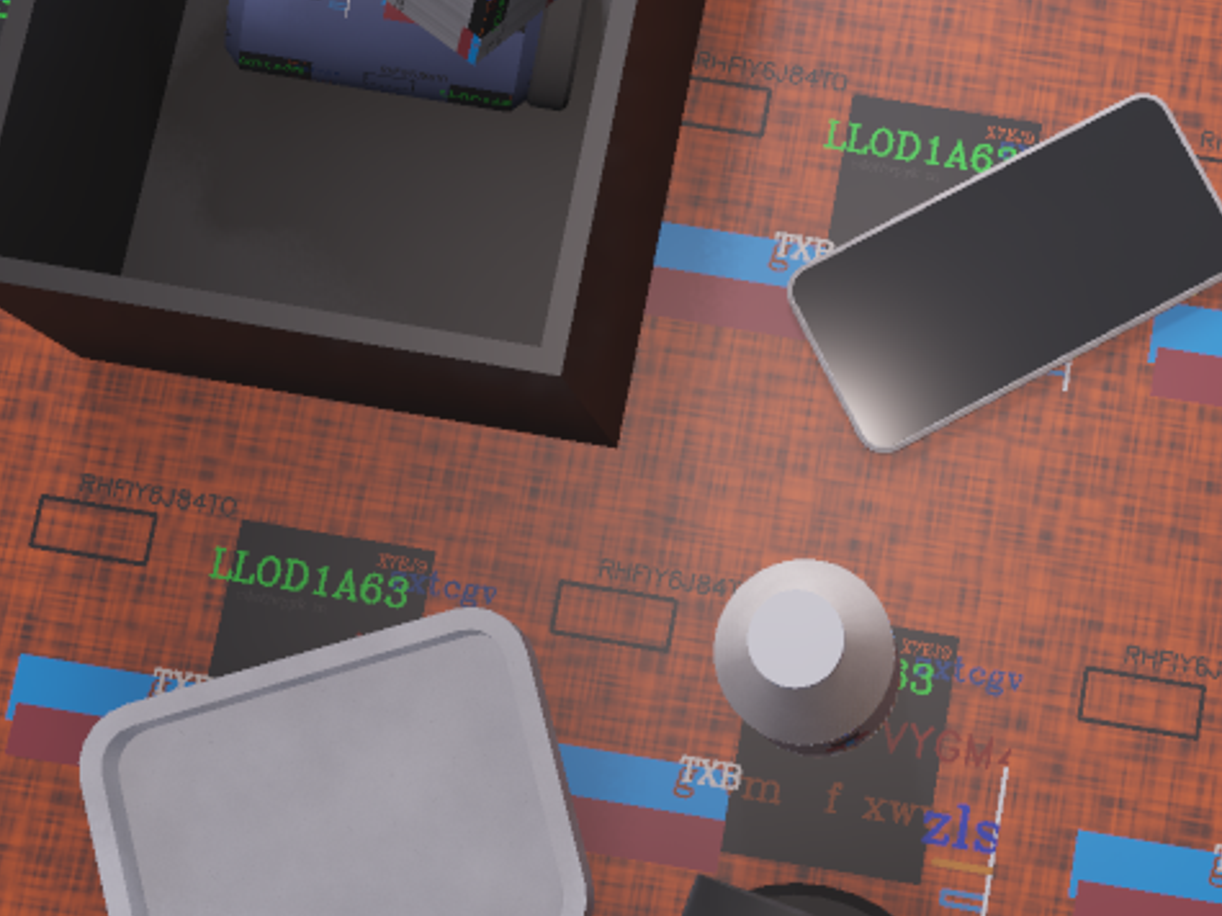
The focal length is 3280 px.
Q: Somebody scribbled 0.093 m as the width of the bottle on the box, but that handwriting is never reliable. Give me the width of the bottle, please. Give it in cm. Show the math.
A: Depth ≈ 105.6 cm
Endpoints: (740, 587), (880, 727)
Span in pixels = √((880 - 740)² + (727 - 587)²) = 198 px
Actual span = depth × span in pixels / focal length = 105.6 × 198 / 3280 = 6.4 cm
